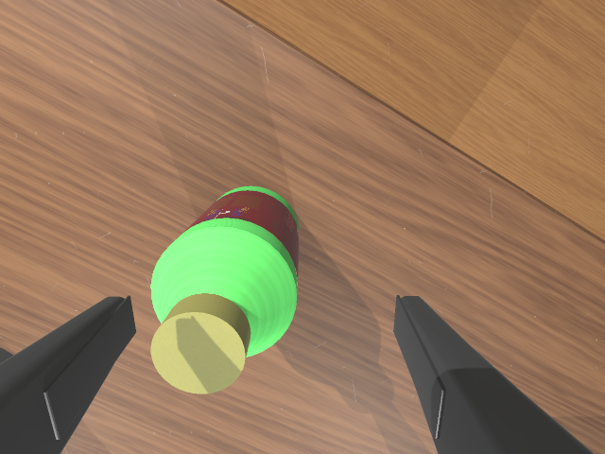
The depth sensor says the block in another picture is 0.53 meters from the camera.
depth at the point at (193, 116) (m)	0.228
